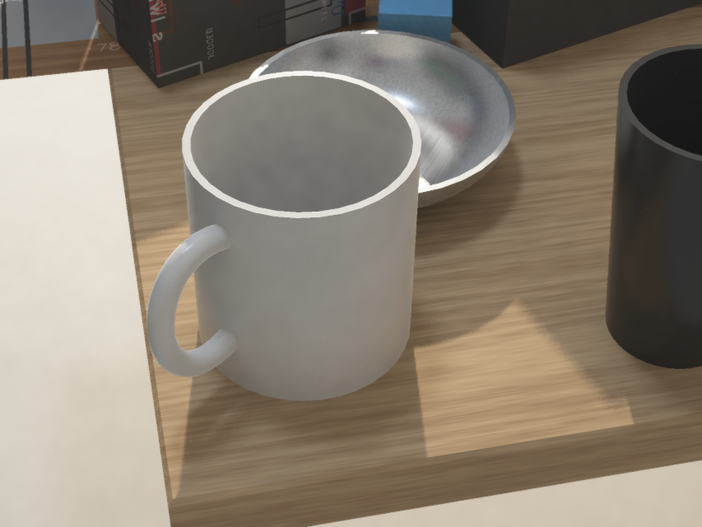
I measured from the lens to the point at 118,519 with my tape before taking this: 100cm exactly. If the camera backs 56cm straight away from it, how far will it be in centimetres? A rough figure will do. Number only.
156
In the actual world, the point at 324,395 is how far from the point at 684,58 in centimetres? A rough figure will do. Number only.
15
